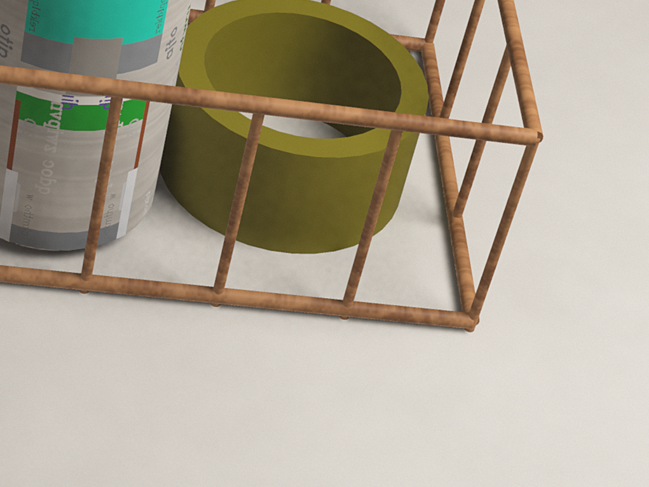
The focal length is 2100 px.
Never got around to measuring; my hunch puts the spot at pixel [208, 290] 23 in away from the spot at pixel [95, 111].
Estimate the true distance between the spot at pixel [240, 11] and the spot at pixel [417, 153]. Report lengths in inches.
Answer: 3.7 in
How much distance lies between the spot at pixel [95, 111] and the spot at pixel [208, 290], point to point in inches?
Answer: 3.2 in
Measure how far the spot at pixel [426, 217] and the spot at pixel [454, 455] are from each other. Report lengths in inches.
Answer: 4.9 in
